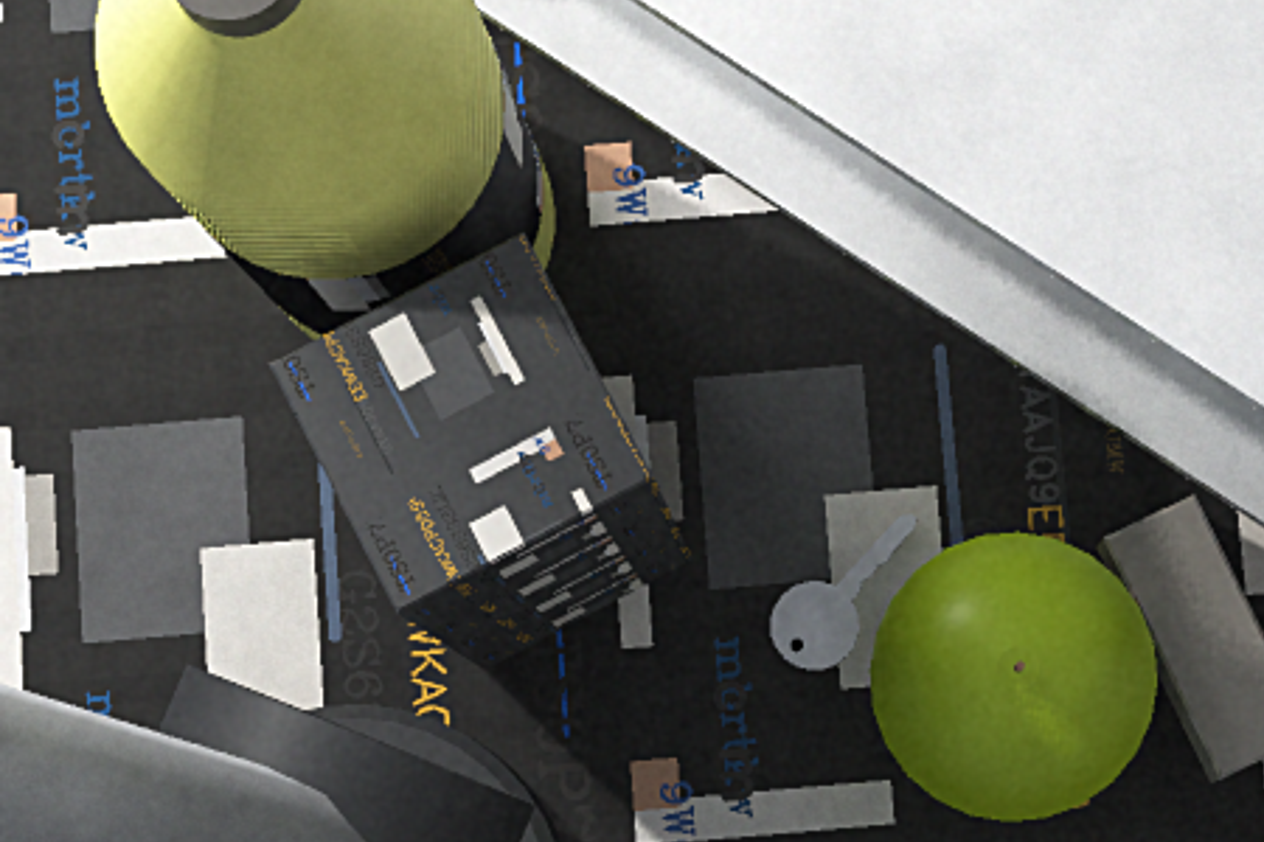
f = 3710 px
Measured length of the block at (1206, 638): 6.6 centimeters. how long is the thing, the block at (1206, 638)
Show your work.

Real size ≈ 6.6 cm (as stated)
No estimate is needed, so the answer is 6.6 cm.
